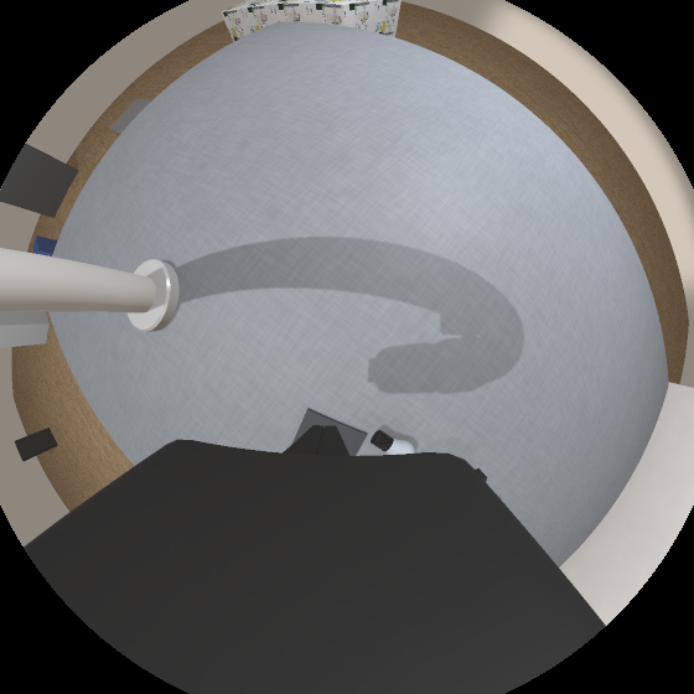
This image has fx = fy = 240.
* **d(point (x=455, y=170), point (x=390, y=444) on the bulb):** 32.7cm
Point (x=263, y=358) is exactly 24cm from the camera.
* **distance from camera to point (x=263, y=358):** 24cm
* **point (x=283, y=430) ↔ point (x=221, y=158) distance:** 36.8cm
